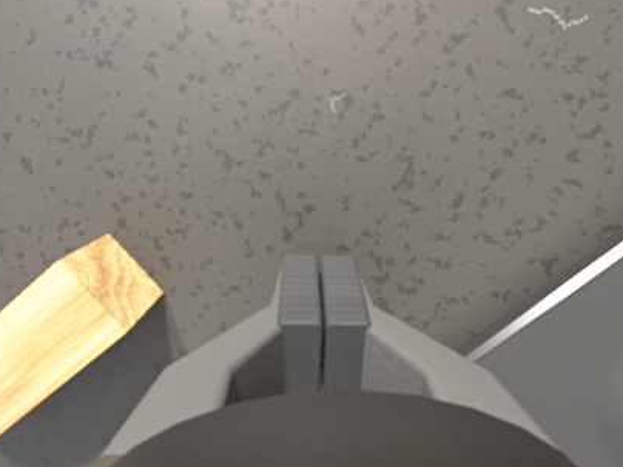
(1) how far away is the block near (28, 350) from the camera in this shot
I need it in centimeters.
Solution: The camera is 10 centimeters from the block near (28, 350).
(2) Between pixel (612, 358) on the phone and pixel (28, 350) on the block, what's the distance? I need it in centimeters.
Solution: About 14.5 centimeters apart.
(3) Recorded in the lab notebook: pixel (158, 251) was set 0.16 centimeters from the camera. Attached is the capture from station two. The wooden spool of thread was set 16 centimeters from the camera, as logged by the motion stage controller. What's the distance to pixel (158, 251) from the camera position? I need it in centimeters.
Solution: 0.16 centimeters can't be right. It looks like about 11.6 centimeters.
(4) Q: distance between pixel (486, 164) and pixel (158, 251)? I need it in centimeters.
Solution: Roughly 9 centimeters.
